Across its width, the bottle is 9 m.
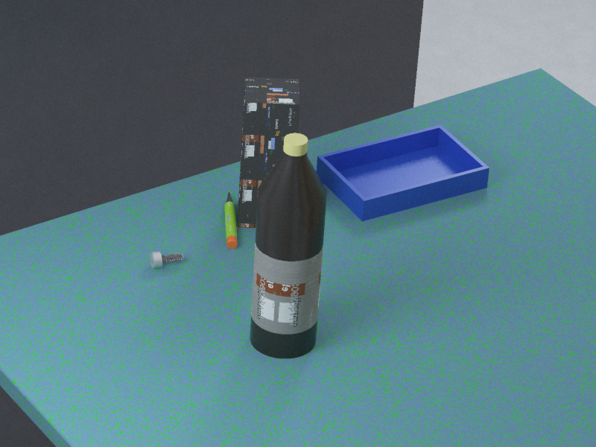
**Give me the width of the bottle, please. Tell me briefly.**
It looks closer to 9 cm, so I'd double-check that 9 m.

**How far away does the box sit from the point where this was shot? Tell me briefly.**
340 cm or so.

